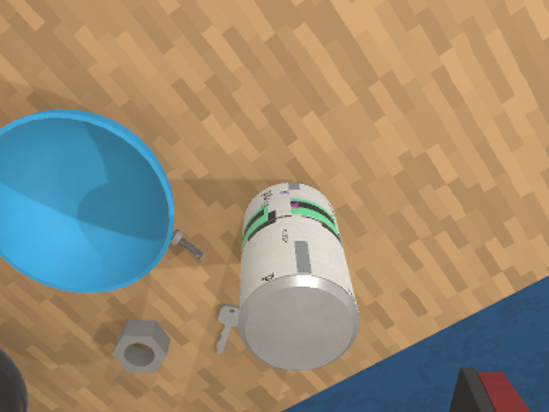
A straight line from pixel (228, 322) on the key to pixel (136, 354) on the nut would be 83 mm long.
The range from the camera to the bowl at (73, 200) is 396 mm.
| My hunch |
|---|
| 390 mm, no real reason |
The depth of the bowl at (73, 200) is 396 mm.
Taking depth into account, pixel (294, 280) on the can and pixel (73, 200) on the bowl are 189 mm apart.
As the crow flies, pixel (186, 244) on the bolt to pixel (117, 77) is 125 mm.
